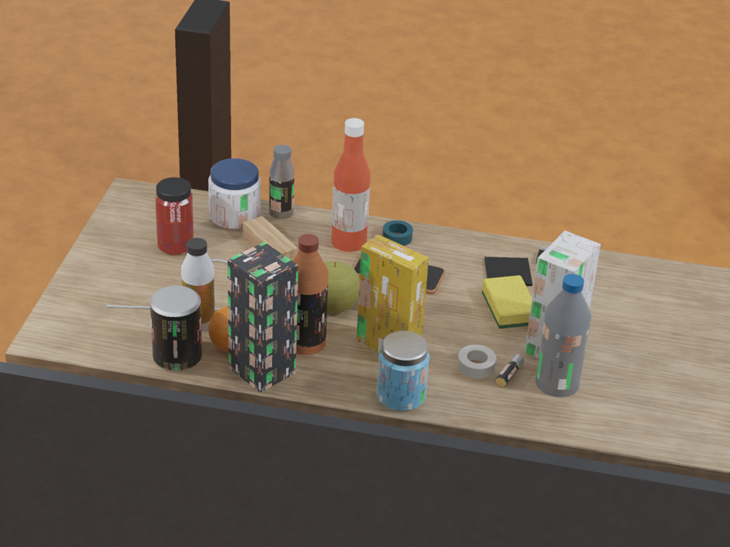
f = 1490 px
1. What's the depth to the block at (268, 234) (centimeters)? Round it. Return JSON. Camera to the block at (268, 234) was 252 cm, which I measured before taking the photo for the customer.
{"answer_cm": 252}
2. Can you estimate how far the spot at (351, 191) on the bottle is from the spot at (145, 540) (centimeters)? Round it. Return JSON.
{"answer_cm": 70}
